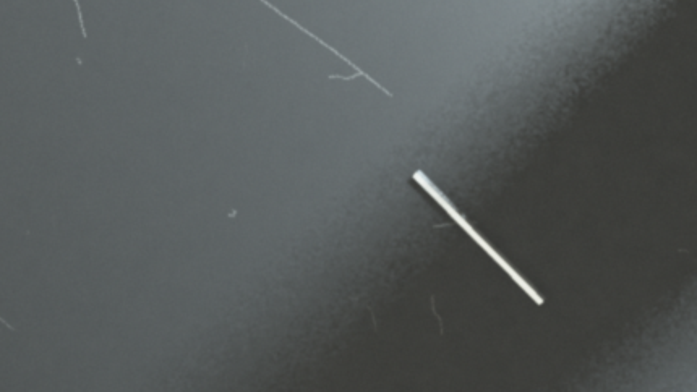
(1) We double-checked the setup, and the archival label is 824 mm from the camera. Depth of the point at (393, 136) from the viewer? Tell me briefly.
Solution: 198 mm.
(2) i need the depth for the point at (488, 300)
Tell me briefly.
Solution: Roughly 203 mm from the viewpoint.
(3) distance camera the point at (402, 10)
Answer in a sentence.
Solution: Its depth is about 185 mm.
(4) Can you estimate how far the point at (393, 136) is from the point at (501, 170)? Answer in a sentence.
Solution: It's about 43 mm.
